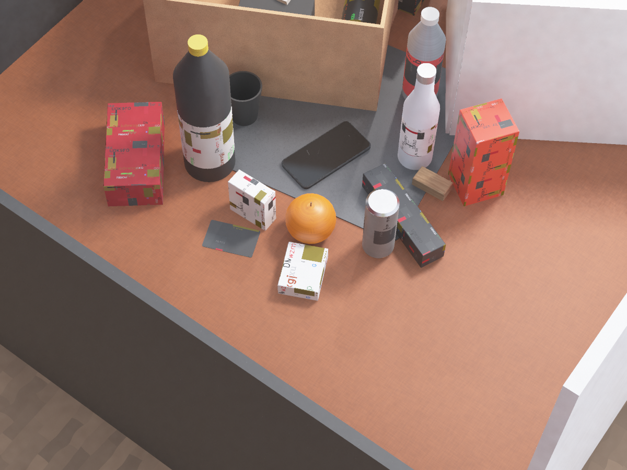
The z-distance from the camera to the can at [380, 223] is 2 m.
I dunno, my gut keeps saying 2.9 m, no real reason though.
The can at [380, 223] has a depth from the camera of 2 m.
